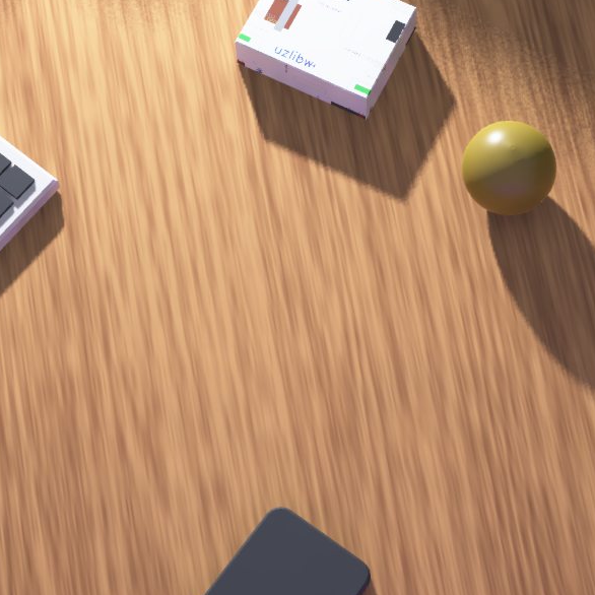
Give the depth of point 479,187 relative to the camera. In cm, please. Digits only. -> 121.2
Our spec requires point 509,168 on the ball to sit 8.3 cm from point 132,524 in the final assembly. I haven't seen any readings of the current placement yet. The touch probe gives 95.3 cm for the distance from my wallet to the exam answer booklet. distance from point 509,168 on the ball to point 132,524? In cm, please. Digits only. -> 30.1
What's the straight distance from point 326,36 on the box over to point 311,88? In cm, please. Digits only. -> 3.4
